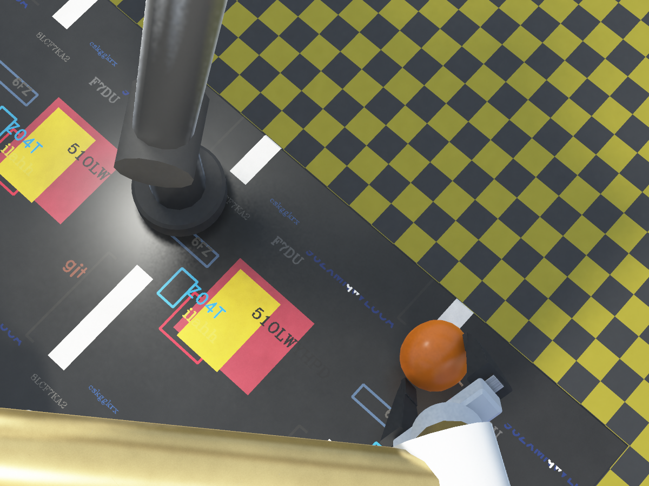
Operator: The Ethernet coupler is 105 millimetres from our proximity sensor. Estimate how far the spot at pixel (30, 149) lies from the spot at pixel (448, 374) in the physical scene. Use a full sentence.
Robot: Between the spot at pixel (448, 374) and the spot at pixel (30, 149), the distance is 567 millimetres.
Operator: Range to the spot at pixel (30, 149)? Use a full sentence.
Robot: The spot at pixel (30, 149) has a depth from the camera of 1527 millimetres.
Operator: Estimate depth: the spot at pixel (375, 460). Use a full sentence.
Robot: The distance between the lens and the spot at pixel (375, 460) is 1061 millimetres.
